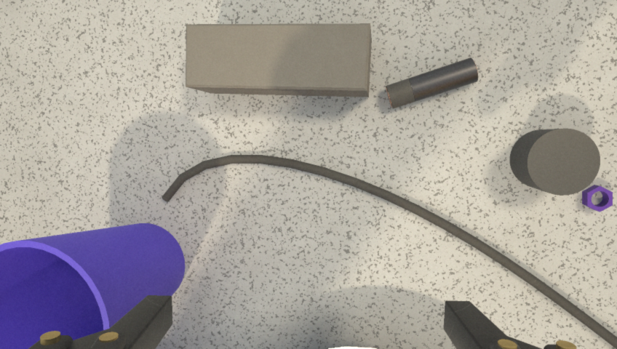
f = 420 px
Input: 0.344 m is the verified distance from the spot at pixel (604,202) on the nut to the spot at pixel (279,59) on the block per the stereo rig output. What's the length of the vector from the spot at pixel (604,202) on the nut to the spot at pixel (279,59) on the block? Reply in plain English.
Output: A string stretched from the spot at pixel (604,202) on the nut to the spot at pixel (279,59) on the block would measure 0.344 m.
